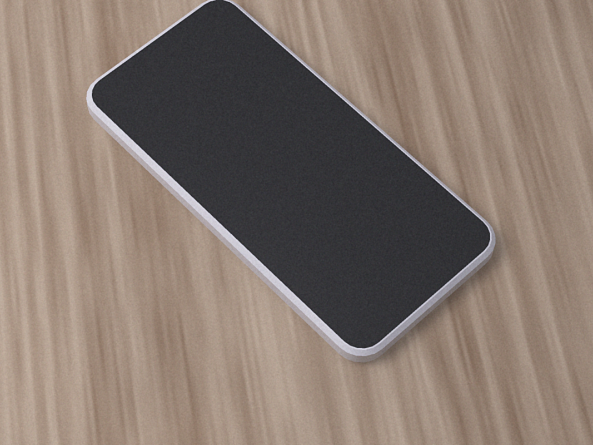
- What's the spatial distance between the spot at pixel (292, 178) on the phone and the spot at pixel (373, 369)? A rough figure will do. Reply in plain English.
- The segment joining the spot at pixel (292, 178) on the phone and the spot at pixel (373, 369) has a length of 3 inches.
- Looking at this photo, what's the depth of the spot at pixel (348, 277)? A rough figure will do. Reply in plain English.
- The distance from the camera to the spot at pixel (348, 277) is 21 inches.
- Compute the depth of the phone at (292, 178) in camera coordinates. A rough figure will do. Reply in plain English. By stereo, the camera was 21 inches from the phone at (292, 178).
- The range from the camera to the phone at (292, 178) is 21 inches.
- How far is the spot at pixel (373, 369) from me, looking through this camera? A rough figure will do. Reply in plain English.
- Measured from the camera, the spot at pixel (373, 369) is 20 inches away.
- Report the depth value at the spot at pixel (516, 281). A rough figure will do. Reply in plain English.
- The range from the camera to the spot at pixel (516, 281) is 21 inches.
